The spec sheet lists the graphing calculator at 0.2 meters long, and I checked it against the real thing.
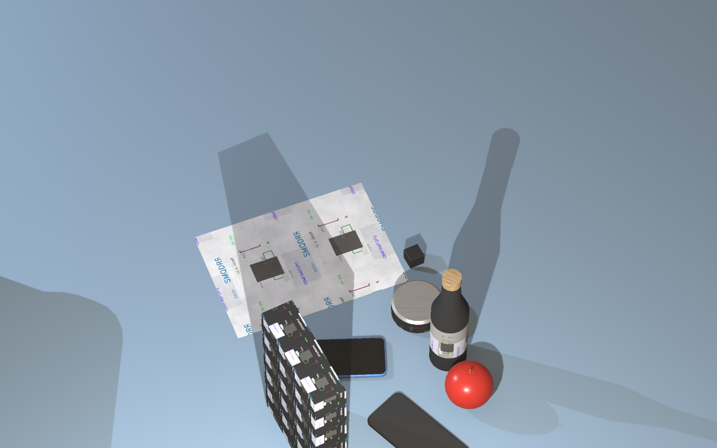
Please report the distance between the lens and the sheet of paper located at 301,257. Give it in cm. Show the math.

Physical size ≈ 29.5 cm
Edges: (216, 287), (384, 231)
Apparent size = √((384 - 216)² + (287 - 231)²) = 177 px
Focal length ≈ 2630 px
Depth = focal length · physical size / apparent size = 2630 · 29.5 / 177 = 438.3 cm
